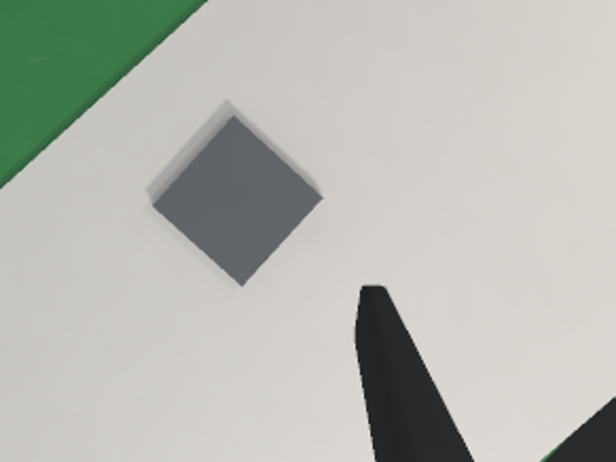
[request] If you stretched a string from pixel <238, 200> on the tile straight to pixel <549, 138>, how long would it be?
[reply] approximately 17.5 cm
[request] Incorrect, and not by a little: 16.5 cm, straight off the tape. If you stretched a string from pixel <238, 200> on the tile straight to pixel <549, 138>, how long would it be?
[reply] 16.5 cm
